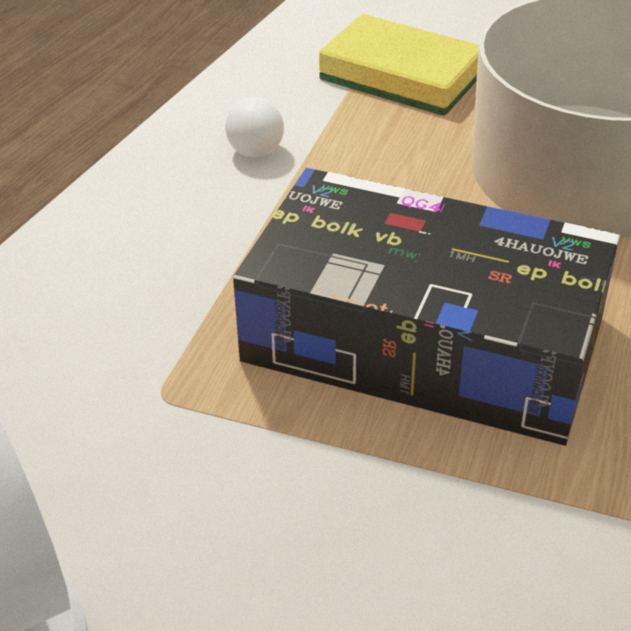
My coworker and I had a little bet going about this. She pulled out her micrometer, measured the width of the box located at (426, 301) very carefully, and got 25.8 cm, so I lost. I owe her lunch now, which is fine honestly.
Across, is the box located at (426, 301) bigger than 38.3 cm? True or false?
False

